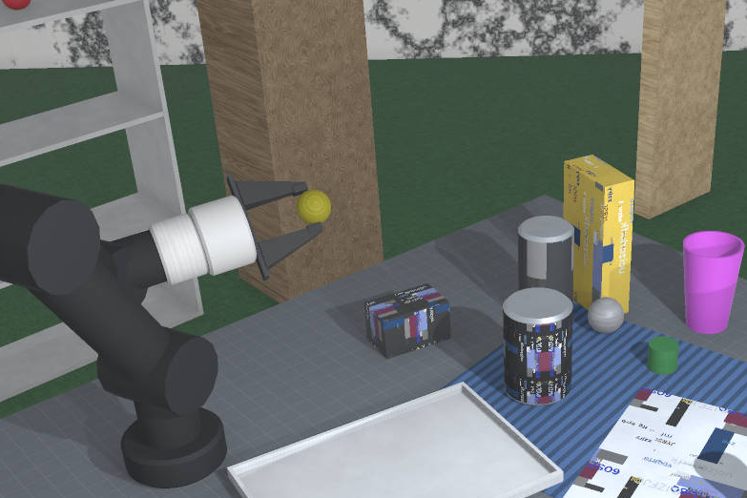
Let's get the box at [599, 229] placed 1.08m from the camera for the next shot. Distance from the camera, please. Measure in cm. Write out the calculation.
Actual size ≈ 16.5 cm
Edges: (599, 158), (599, 298)
Size in the image = 298 - 158 = 140 px
Focal length ≈ 1140 px
Distance from the camera = focal length · actual size / size in the image = 1140 · 16.5 / 140 = 134.4 cm
